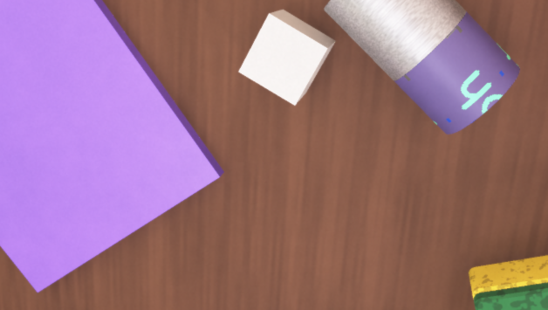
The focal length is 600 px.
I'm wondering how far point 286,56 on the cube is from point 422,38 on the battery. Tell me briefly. 4.7 cm or so.
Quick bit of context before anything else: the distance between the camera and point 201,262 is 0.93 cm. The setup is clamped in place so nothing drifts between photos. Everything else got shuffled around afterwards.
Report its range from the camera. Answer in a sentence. It looks closer to 26.6 cm, so I'd double-check that 0.93 cm.
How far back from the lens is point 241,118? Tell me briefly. Depth: 24.2 cm.
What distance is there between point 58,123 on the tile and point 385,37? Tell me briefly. About 14.3 cm.
